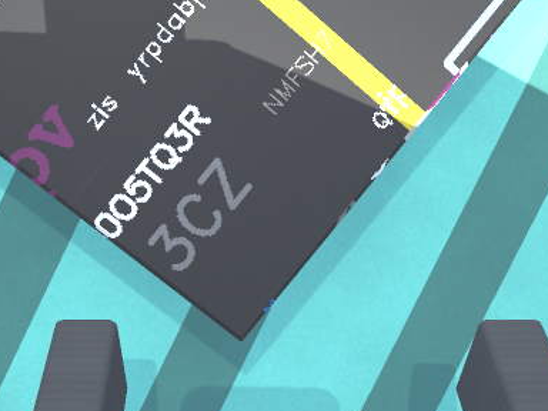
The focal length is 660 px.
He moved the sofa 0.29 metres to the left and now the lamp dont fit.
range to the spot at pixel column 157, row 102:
0.09 metres
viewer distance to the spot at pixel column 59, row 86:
0.09 metres
